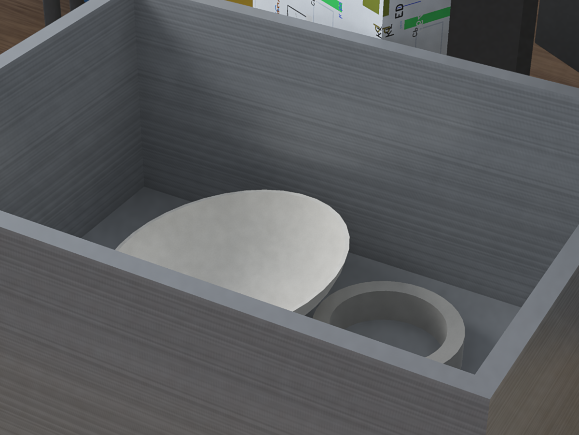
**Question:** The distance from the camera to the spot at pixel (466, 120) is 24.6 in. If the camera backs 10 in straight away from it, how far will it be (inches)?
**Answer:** 34.6 in

